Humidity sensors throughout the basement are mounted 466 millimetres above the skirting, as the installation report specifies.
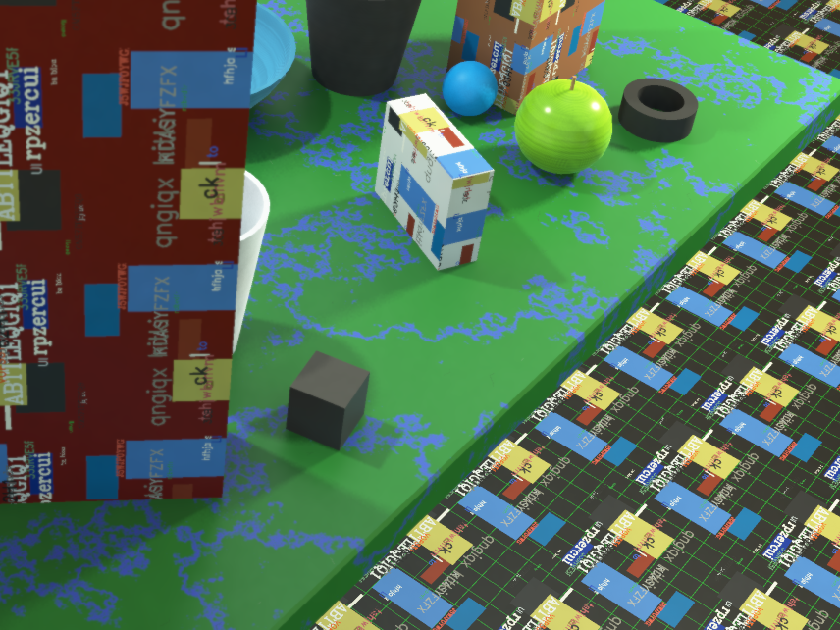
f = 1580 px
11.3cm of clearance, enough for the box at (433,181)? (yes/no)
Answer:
yes
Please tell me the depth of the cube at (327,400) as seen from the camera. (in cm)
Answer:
It's roughly 81.4cm from the lens.
